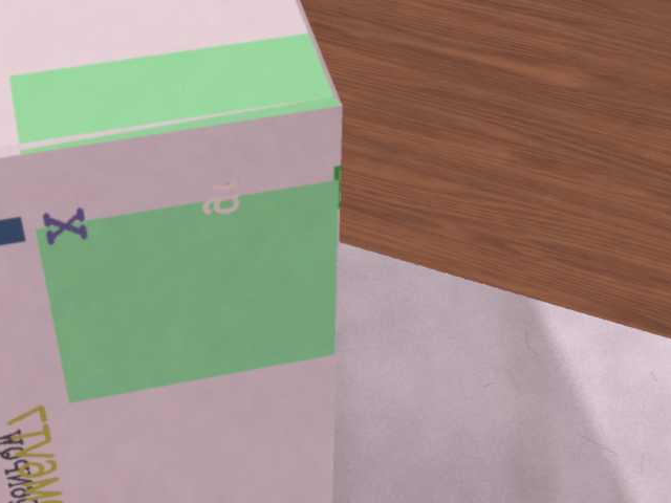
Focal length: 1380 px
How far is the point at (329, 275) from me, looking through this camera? 16.8 cm.
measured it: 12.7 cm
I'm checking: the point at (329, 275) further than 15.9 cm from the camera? Nope.
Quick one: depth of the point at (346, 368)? 28.2 cm.
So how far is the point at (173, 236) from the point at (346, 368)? 16.6 cm.
